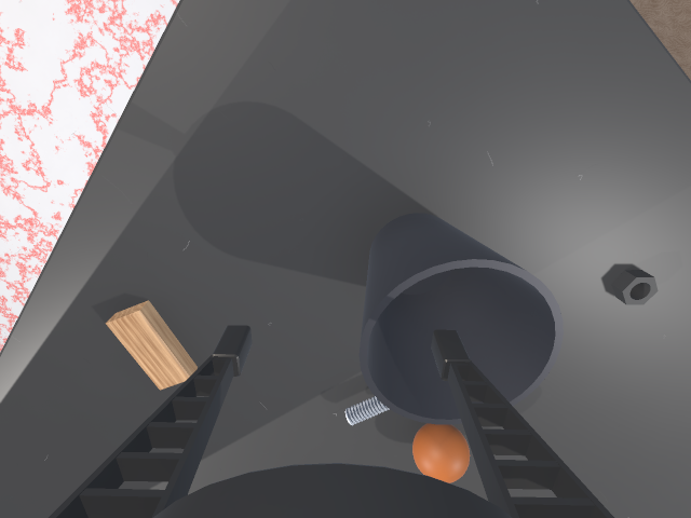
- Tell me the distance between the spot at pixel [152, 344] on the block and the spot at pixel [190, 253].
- 6.4 cm.
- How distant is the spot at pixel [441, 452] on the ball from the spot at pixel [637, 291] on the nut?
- 16.3 cm.
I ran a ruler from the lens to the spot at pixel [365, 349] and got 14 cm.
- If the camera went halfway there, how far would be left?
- 7 cm.
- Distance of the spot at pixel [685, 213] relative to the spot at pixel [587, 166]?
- 7.1 cm.
